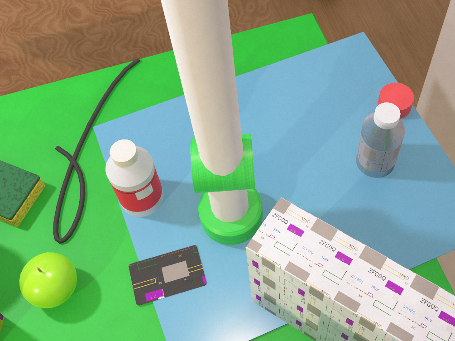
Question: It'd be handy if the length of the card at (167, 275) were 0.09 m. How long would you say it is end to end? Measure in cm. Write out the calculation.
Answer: Distance from the camera ≈ 77.4 cm
Opposite edges: (132, 285), (201, 265)
Size in the image = √((201 − 132)² + (285 − 265)²) = 72 px
Focal length ≈ 640 px
Physical size = distance from the camera × size in the image / focal length = 77.4 × 72 / 640 = 8.7 cm
